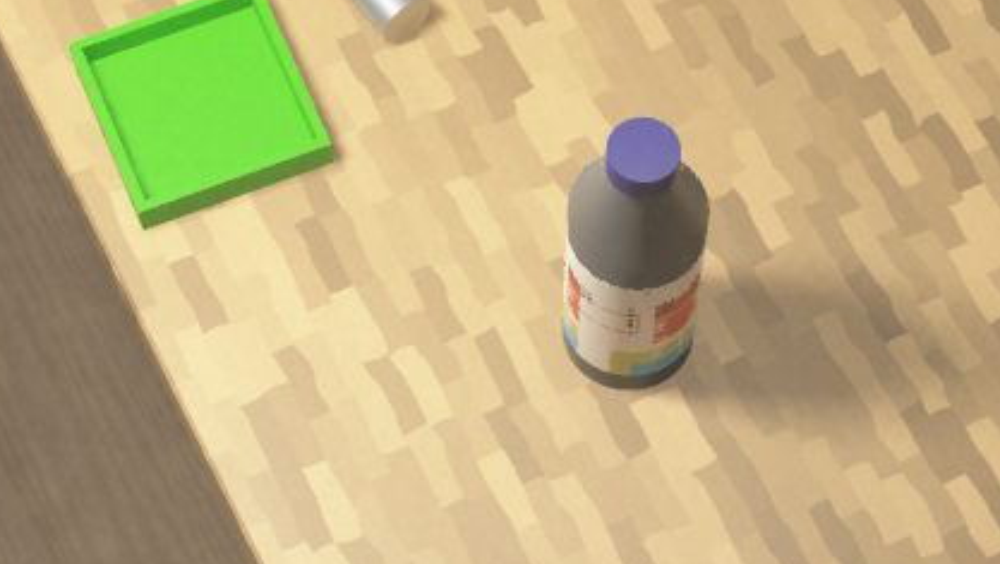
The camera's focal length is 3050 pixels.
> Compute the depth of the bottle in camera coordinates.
1.24m
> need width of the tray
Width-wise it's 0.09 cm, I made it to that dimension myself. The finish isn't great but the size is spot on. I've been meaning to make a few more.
Roughly 0.09m. The 0.09 cm figure must have the wrong number or unit.
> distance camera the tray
1.4m
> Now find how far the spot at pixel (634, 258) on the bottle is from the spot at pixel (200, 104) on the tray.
0.26m
